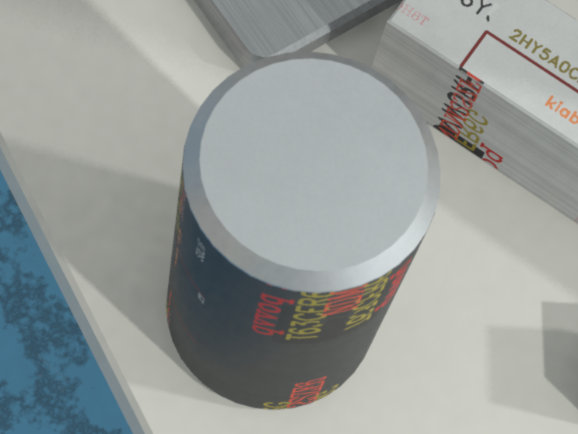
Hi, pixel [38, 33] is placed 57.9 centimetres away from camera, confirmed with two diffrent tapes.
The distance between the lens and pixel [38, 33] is 57.9 centimetres.
